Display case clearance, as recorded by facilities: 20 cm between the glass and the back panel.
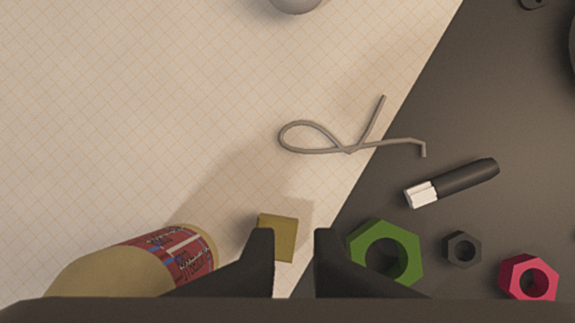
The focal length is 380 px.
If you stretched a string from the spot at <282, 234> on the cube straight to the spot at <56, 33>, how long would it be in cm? About 19 cm.
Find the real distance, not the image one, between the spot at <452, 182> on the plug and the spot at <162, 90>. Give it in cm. About 19 cm.
